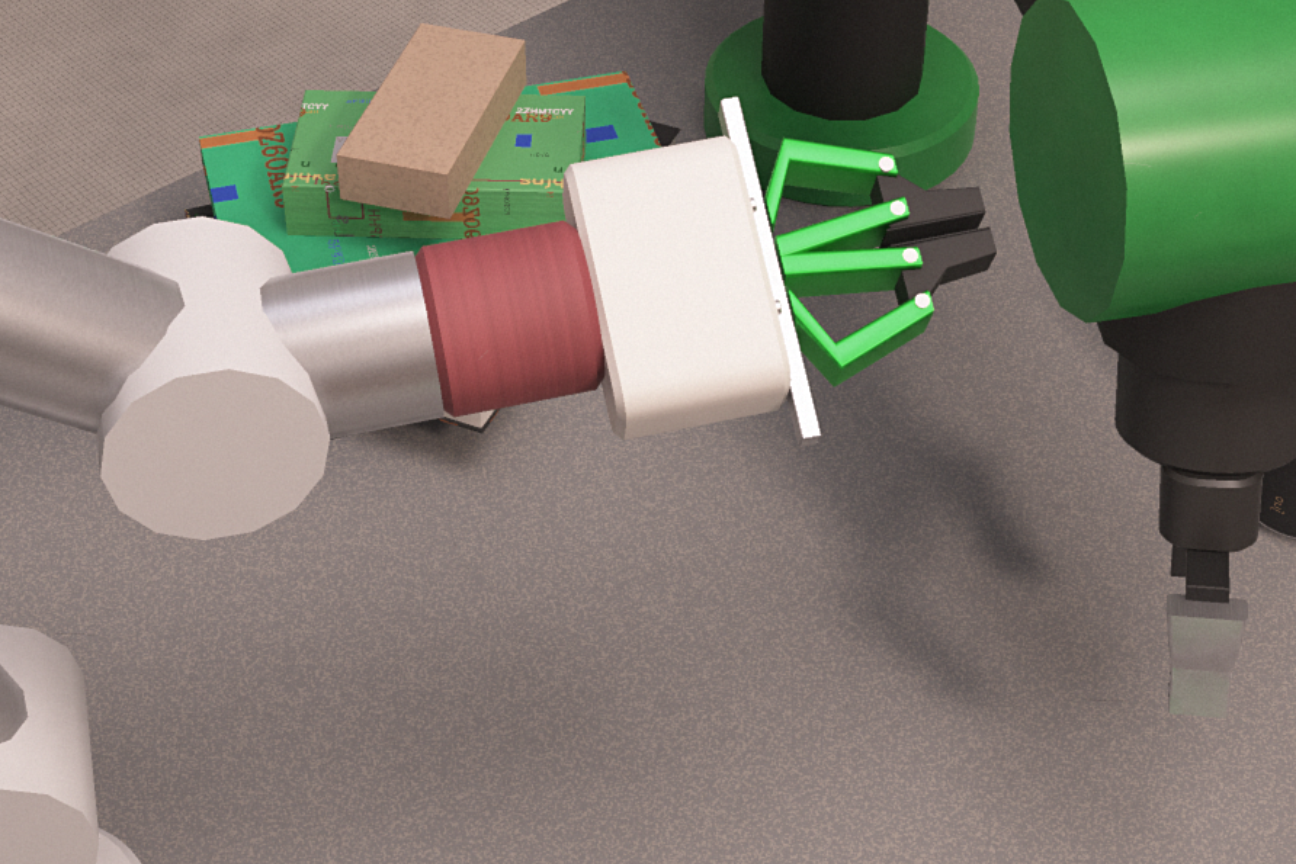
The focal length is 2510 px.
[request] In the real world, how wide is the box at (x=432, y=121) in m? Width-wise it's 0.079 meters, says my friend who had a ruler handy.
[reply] 0.079 meters
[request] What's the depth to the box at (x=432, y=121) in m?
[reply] 1.54 meters from the camera.
